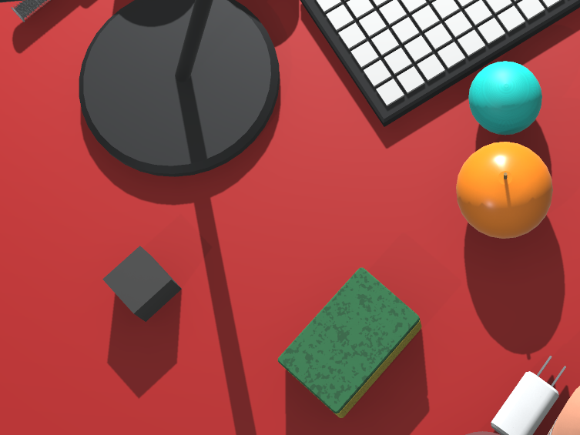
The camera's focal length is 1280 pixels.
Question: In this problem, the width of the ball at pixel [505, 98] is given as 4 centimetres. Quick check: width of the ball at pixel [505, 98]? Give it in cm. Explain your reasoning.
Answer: Physical span ≈ 4.0 cm, as given
No estimate is needed, so the answer is 4.0 cm.
